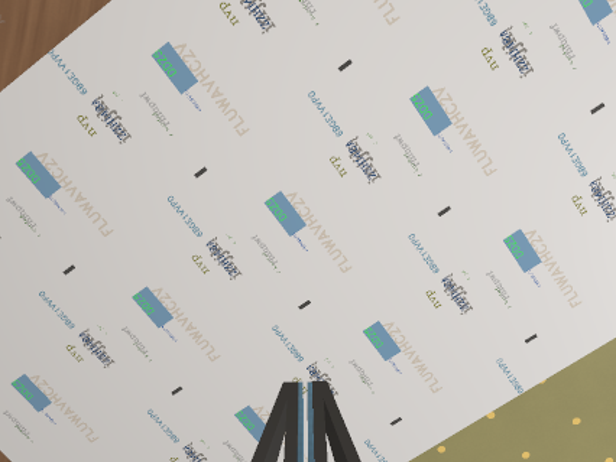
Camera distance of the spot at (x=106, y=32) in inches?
6.9 inches
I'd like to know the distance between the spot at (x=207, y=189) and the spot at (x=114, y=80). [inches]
1.9 inches
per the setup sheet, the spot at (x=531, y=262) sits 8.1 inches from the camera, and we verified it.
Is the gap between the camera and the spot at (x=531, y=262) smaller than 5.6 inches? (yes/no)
No
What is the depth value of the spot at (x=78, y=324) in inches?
8.5 inches
